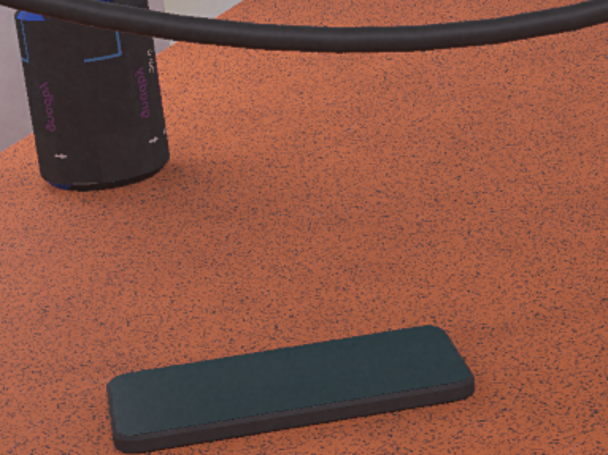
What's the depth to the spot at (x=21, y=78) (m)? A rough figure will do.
1.8 m
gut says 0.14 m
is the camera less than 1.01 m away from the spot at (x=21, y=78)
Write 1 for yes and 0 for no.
0
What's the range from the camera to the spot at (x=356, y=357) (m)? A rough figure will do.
0.79 m
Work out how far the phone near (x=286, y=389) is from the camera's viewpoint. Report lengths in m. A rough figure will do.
0.76 m
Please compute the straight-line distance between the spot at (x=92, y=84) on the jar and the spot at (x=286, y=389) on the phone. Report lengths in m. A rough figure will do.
0.37 m
